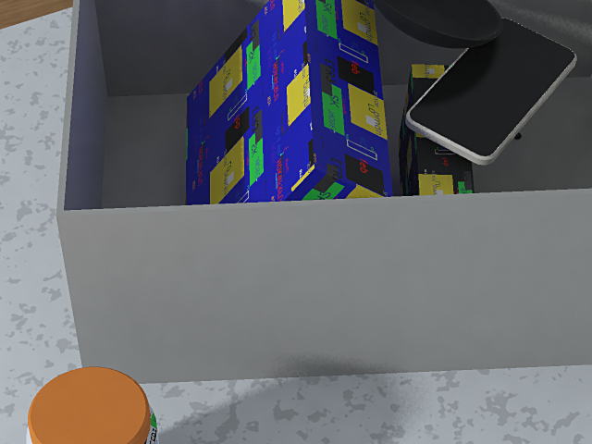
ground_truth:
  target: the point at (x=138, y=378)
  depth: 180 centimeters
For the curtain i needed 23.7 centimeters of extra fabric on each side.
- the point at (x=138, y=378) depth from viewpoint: 180 centimeters.
